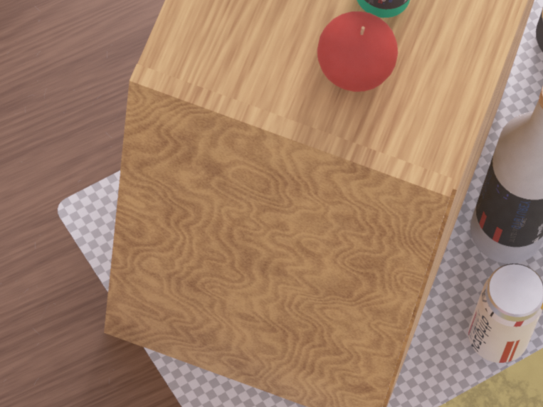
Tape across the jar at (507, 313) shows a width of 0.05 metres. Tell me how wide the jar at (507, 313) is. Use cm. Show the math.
Physical size ~ 5.0 cm (your figure)
So the width is 5.0 cm.
